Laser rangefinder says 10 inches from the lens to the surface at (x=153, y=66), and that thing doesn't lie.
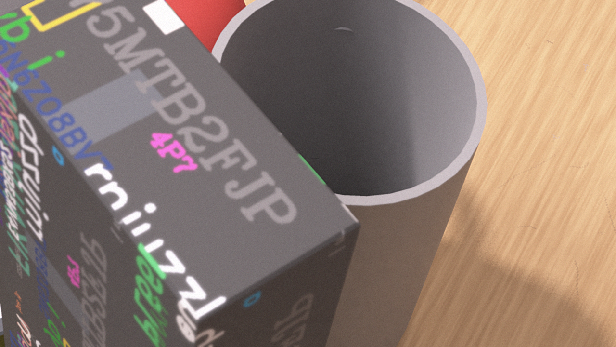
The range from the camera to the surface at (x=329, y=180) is 17 inches.
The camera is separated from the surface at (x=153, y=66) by 10 inches.
